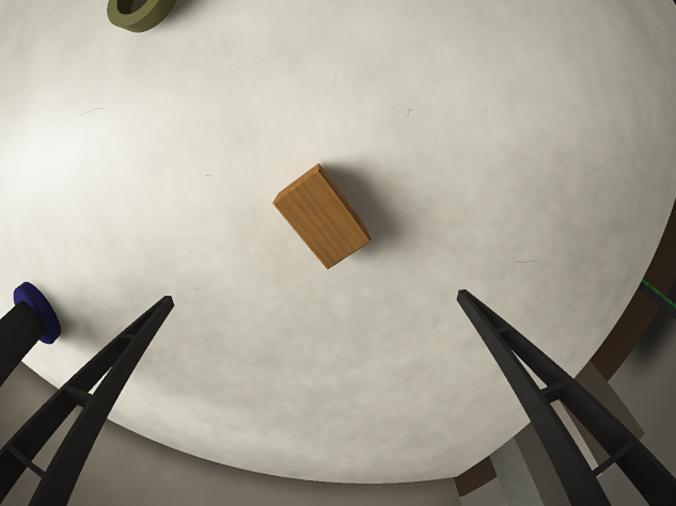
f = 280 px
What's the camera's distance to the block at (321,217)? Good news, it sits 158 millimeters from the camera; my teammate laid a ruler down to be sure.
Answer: 158 millimeters
